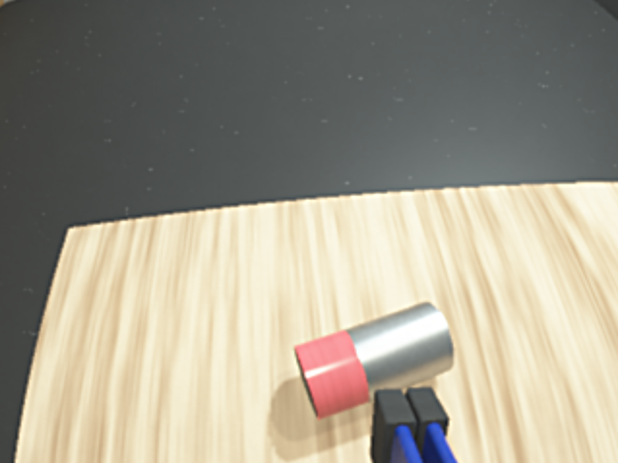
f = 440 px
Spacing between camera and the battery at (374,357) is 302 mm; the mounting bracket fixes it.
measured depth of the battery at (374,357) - 302 mm
